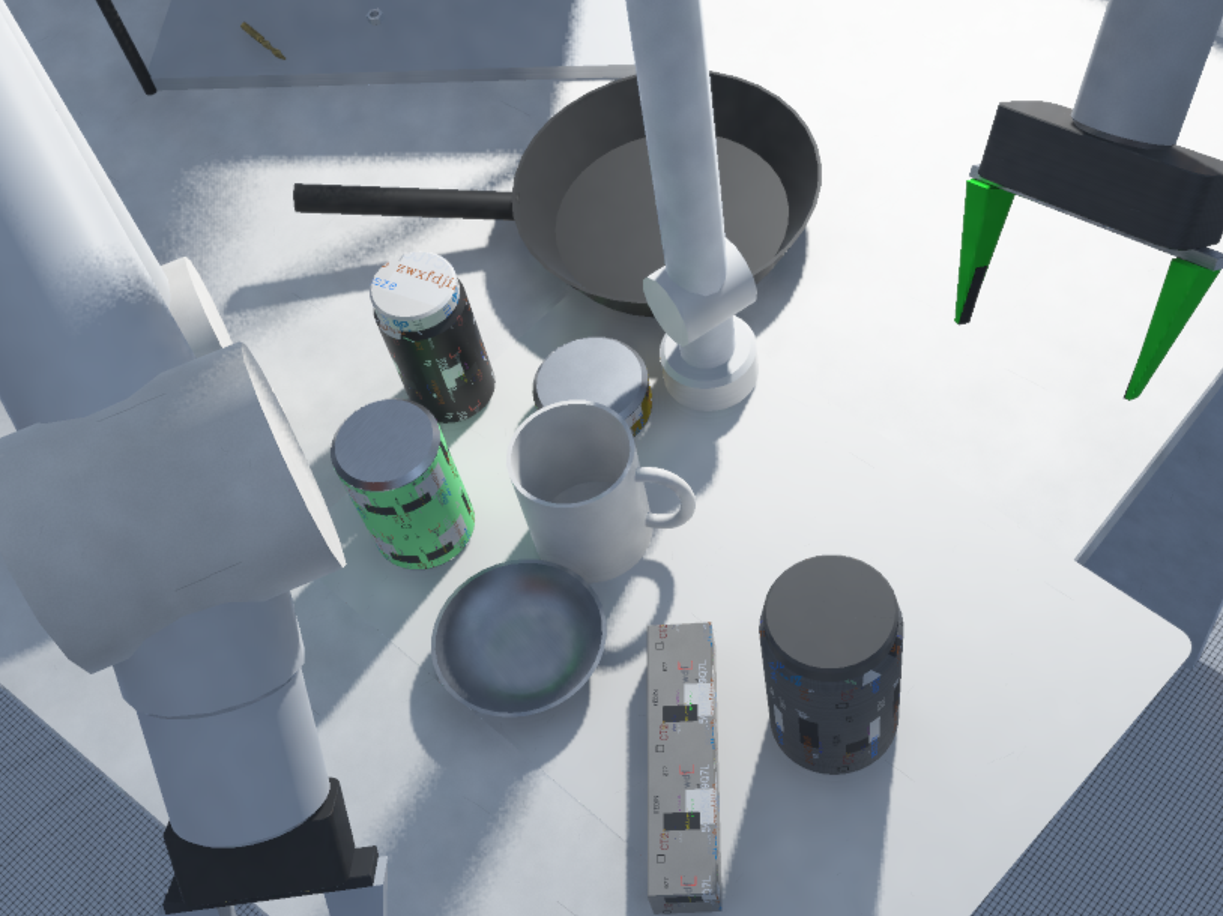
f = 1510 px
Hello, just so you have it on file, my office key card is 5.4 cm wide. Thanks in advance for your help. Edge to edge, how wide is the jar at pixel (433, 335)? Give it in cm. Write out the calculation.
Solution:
Depth ~ 105.4 cm
Opposite edges: (390, 353), (474, 322)
Apparent span = sqrt((474 - 390)**2 + (353 - 322)**2) = 90 px
Real span = depth * apparent span / focal length = 105.4 * 90 / 1510 = 6.3 cm
